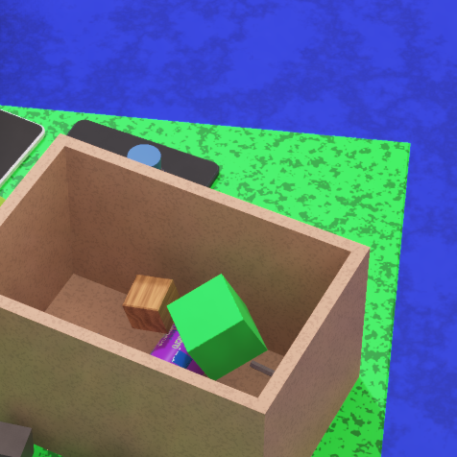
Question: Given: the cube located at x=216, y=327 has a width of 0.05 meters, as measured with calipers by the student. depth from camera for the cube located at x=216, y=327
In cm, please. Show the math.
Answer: Real span = 5.0 cm (from the question)
Edge pixels: (185, 346), (247, 310)
Span in the image = sqrt((247 - 185)^2 + (346 - 310)^2) = 72 px
Focal length: about 2080 px
Distance from the camera = focal length * real span / span in the image = 2080 * 5.0 / 72 = 144.4 cm
